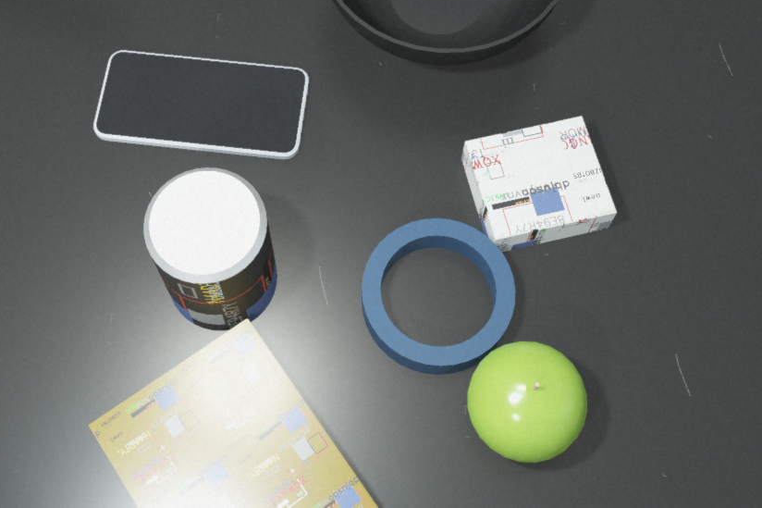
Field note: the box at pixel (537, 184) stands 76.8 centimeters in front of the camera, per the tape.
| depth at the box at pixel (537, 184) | 76.8 centimeters. |
